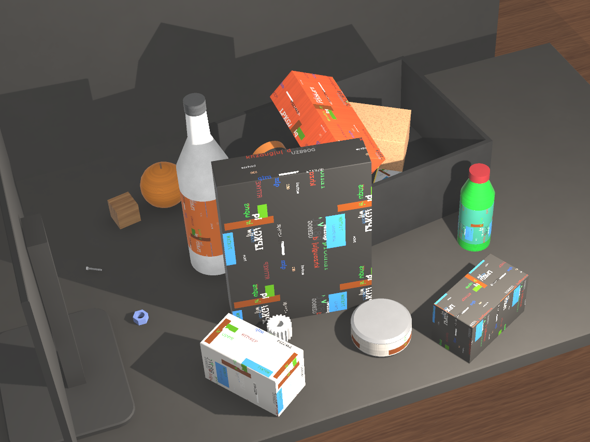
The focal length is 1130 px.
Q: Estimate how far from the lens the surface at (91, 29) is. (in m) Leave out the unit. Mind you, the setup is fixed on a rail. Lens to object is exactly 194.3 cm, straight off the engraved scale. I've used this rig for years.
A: 1.943
